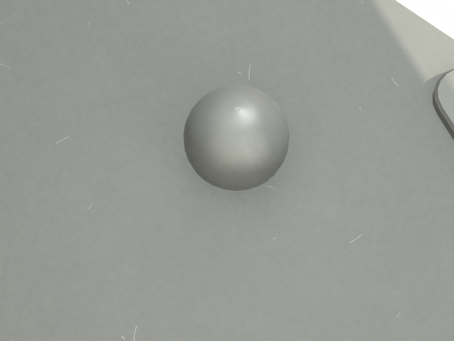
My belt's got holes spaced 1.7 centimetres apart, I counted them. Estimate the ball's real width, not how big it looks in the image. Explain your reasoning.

Distance ≈ 52.2 cm
Opposite edges: (183, 141), (288, 133)
Apparent size = sqrt((288 - 183)^2 + (141 - 133)^2) = 105 px
Focal length ≈ 850 px
Real size = distance * apparent size / focal length = 52.2 * 105 / 850 = 6.4 cm
